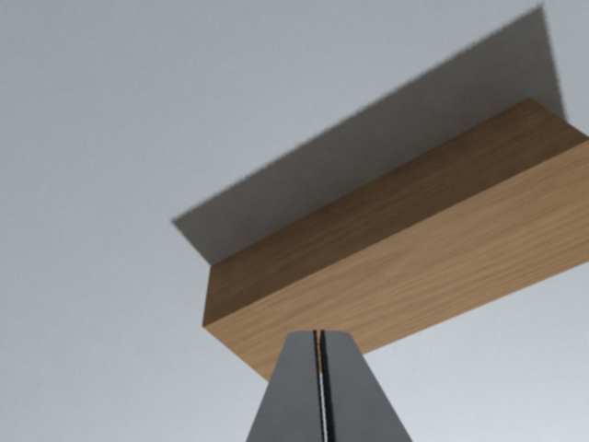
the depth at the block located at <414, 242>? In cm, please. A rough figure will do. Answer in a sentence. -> Measured from the camera, the block located at <414, 242> is 17 centimetres away.
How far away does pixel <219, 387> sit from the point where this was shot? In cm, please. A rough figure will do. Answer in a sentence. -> The camera is separated from pixel <219, 387> by 28 centimetres.
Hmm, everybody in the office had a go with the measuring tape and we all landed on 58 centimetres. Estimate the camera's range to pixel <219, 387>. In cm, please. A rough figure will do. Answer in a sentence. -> The distance from the camera to pixel <219, 387> is 58 centimetres.
